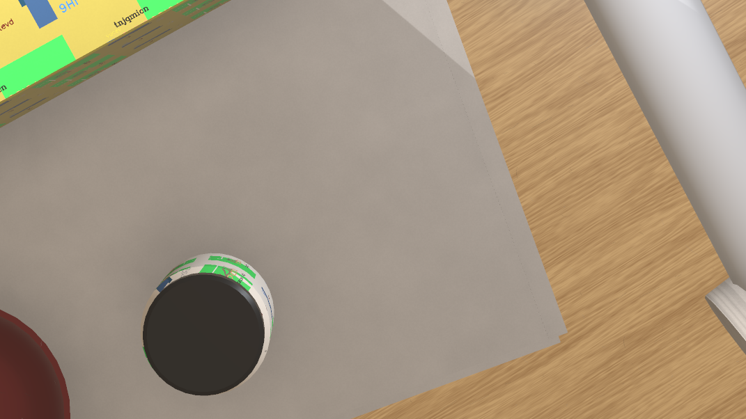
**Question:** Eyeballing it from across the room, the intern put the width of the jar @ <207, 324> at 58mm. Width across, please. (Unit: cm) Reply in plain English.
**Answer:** Roughly 6.2 centimetres.

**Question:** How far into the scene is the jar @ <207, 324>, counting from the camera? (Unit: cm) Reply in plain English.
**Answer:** Somewhere near 109.9 centimetres.

